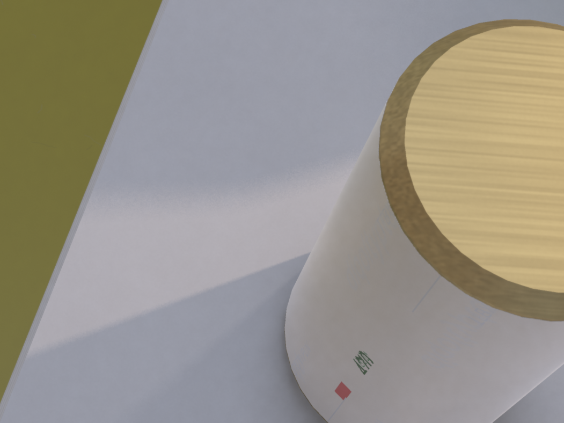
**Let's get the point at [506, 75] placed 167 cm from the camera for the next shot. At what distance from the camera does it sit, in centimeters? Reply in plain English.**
The camera sees the point at [506, 75] at a depth of 27.6 cm.

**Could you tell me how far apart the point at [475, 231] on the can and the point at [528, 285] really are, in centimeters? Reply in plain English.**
The Euclidean distance from the point at [475, 231] on the can to the point at [528, 285] measures 1.4 cm.

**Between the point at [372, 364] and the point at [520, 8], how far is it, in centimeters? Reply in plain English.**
The distance from the point at [520, 8] to the point at [372, 364] is 16.2 cm.

